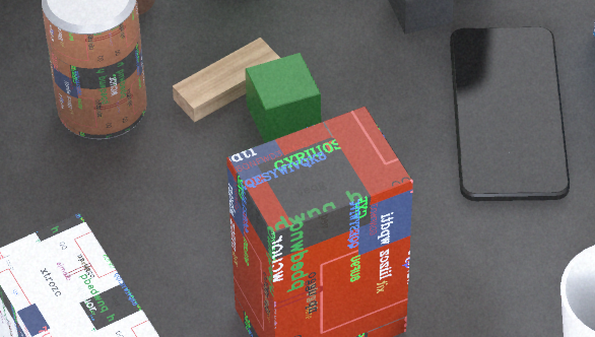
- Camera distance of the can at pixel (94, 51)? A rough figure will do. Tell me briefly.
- In camera coordinates, the can at pixel (94, 51) has a depth of 1.6m.
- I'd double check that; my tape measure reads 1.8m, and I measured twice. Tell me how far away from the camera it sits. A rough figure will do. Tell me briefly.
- The depth of the can at pixel (94, 51) is 1.8m.
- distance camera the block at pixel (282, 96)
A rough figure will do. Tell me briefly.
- The block at pixel (282, 96) sits 1.9m from the camera.
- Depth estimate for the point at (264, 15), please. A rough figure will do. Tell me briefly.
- The distance from the camera to the point at (264, 15) is 2m.
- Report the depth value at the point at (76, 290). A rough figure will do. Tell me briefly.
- The camera sees the point at (76, 290) at a depth of 1.5m.
